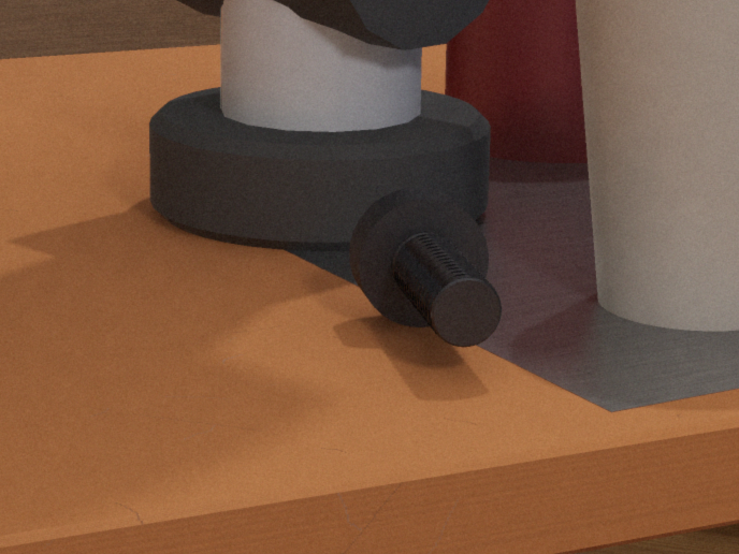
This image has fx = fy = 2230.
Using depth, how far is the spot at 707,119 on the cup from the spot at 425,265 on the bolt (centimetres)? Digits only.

8.9

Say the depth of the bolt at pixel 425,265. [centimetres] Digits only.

60.8

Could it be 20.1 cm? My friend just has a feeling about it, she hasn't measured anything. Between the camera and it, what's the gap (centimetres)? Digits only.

60.8

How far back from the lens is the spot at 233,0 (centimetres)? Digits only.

73.5

